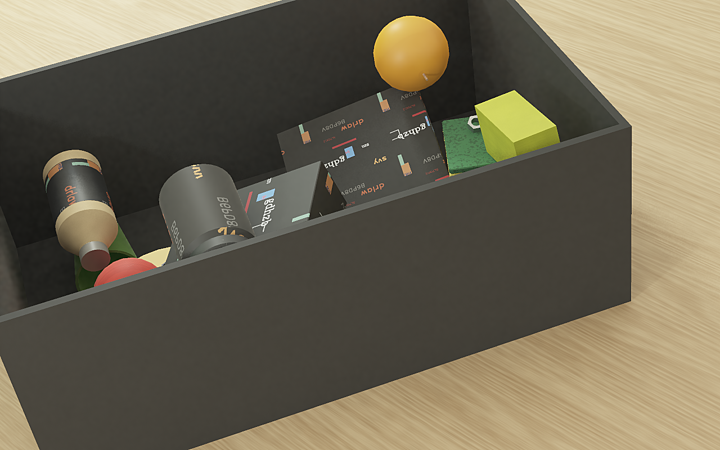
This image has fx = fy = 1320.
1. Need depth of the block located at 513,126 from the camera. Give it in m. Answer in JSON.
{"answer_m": 1.27}
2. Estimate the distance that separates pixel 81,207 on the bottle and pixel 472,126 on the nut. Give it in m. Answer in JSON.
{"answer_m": 0.42}
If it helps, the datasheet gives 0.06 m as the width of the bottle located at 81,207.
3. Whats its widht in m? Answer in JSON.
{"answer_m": 0.06}
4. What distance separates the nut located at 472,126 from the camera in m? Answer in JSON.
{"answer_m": 1.36}
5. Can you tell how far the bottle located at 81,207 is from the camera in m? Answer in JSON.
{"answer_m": 1.34}
